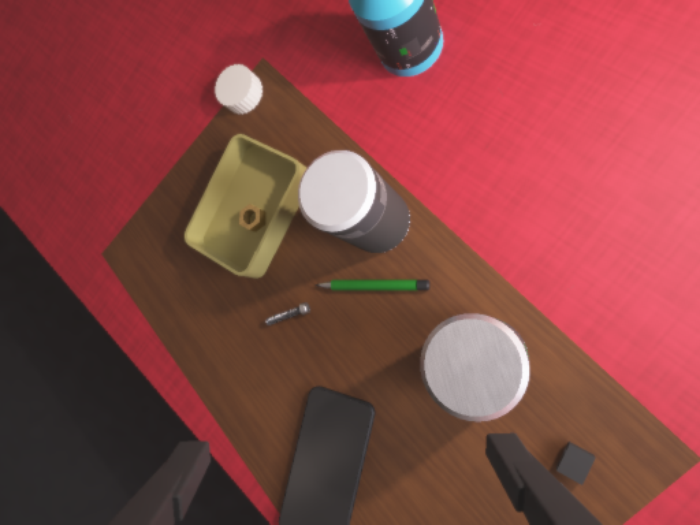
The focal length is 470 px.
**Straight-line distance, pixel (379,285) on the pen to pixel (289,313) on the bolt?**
0.1 m

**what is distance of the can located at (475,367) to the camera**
0.32 m

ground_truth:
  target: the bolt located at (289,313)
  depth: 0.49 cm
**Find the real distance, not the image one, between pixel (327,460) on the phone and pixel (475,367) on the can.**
0.21 m

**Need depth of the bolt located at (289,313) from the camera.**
0.49 cm can't be right. It looks like about 0.49 m.

